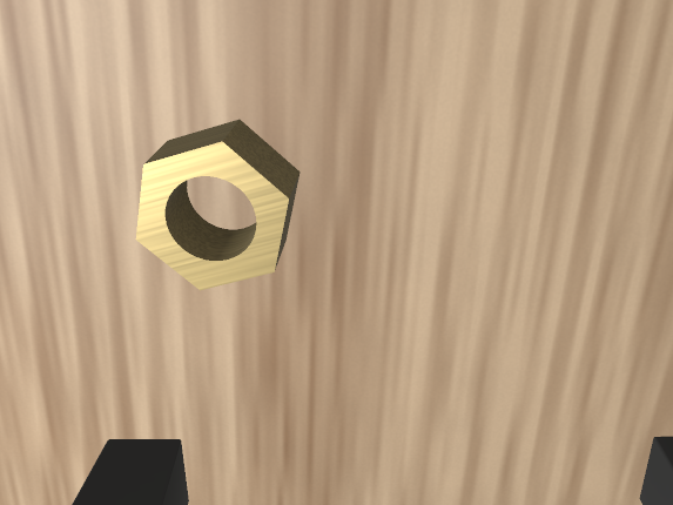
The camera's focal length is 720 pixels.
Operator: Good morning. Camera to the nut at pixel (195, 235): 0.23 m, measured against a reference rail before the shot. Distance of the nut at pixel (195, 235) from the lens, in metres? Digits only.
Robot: 0.23
